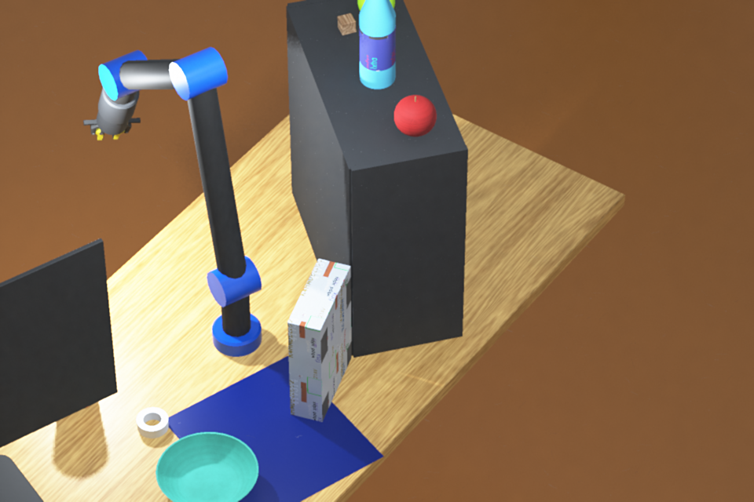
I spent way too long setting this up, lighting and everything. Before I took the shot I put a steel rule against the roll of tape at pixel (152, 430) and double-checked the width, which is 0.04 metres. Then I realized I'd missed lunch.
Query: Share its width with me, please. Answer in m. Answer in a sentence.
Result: I'll go with the given 0.04 metres.
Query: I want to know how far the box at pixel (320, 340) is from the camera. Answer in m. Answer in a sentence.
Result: That's 3.63 metres.
